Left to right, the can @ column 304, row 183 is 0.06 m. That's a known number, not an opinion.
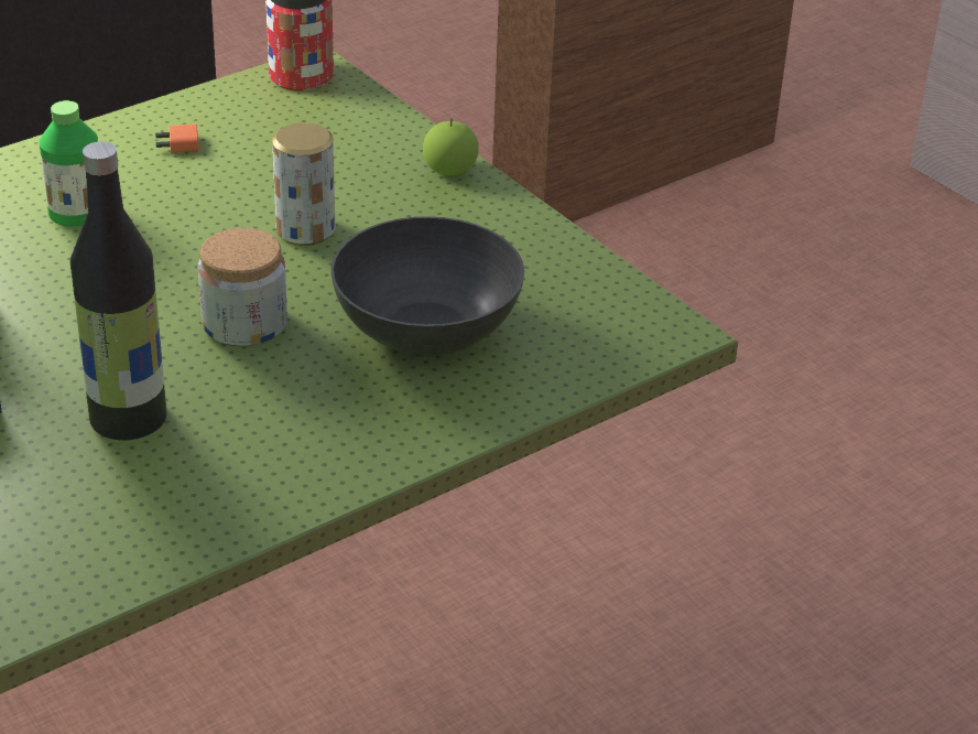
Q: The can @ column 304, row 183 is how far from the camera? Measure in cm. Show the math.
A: Physical size = 6.0 cm (as stated)
Endpoints: (274, 184), (334, 183)
Size in pixels = sqrt((334 - 274)^2 + (184 - 183)^2) = 60 px
Focal length: about 1860 px
Distance = focal length * physical size / size in pixels = 1860 * 6.0 / 60 = 186.0 cm
